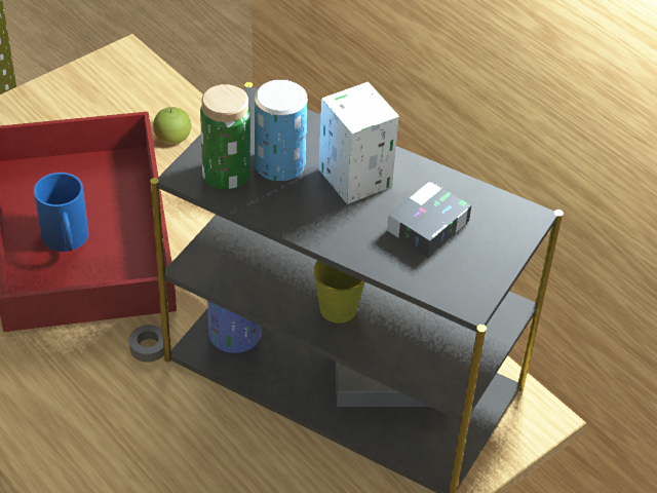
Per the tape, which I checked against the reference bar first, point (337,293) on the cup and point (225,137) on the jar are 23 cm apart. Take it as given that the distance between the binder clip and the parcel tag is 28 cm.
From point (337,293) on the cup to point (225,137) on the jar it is 23 cm.
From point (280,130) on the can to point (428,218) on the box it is 19 cm.
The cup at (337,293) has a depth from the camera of 162 cm.
